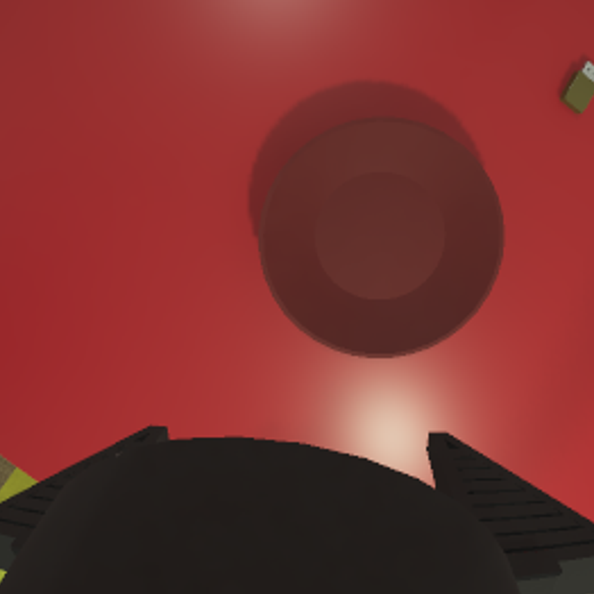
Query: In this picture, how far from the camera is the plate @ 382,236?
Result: Roughly 279 millimeters.
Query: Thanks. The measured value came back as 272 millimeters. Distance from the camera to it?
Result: Based on your figure, 272 millimeters.
